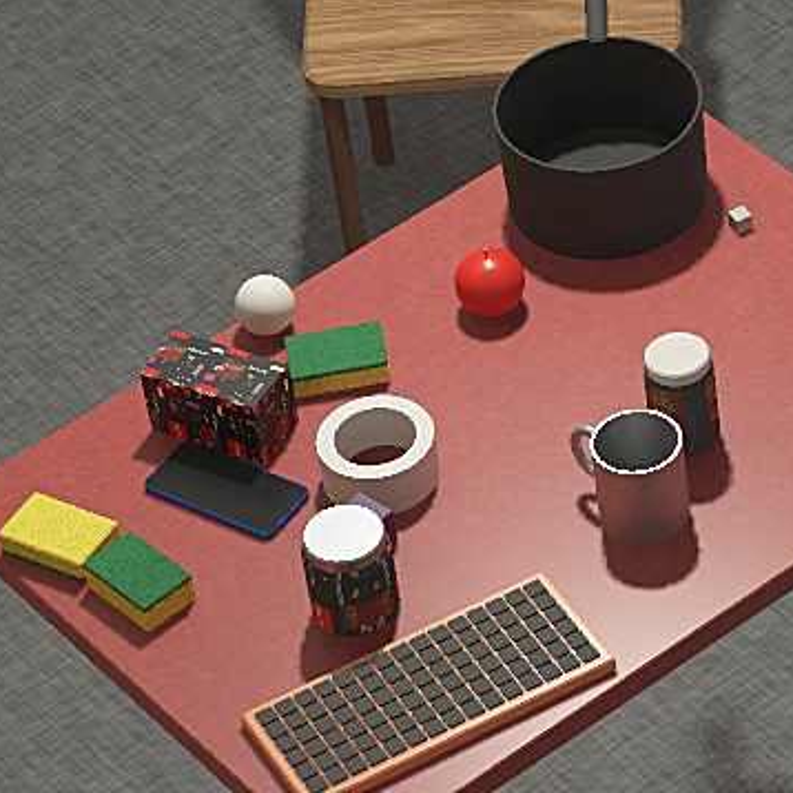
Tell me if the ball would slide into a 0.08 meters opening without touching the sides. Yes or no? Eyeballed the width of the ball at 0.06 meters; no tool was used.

Yes.

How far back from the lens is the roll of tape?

Somewhere near 4.25 meters.

